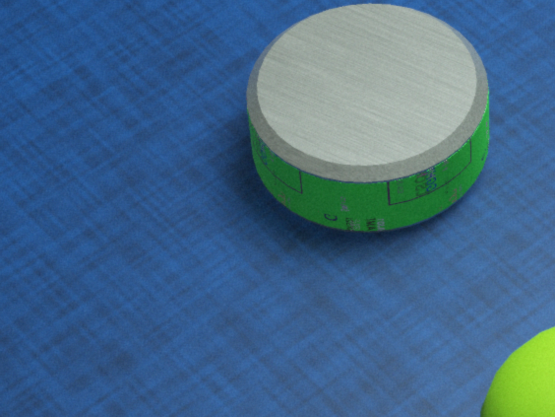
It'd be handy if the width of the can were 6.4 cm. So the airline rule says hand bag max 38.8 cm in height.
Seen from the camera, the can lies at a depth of 88.8 cm.
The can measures 8.3 cm across.
